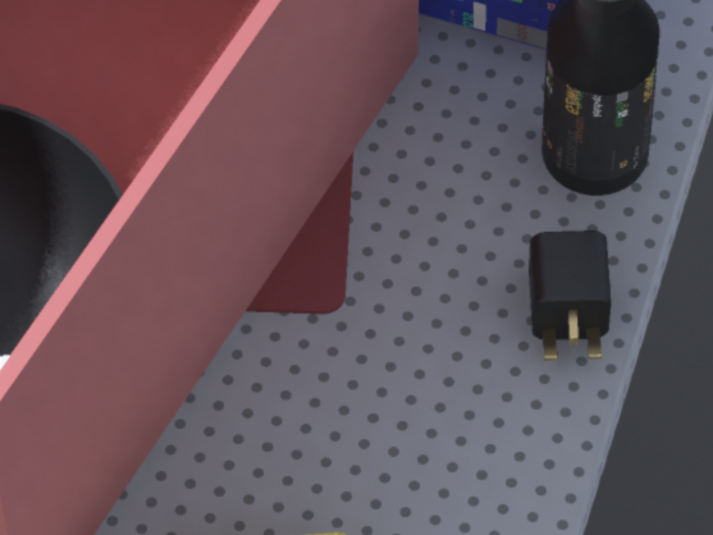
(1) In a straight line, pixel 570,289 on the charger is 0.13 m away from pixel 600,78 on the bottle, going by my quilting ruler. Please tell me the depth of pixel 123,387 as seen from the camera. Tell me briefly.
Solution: It's 2.51 m away.
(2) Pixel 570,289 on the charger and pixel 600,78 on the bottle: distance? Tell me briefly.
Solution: 0.13 m
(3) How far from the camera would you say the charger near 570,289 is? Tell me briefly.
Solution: That's 2.62 m.
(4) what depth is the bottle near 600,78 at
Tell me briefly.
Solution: That's 2.59 m.
